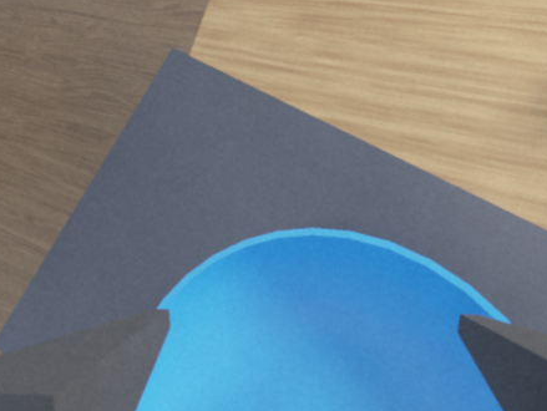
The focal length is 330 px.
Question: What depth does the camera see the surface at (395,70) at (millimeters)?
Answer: About 193 mm

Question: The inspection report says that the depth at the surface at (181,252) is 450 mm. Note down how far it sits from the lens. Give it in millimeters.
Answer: 450 mm

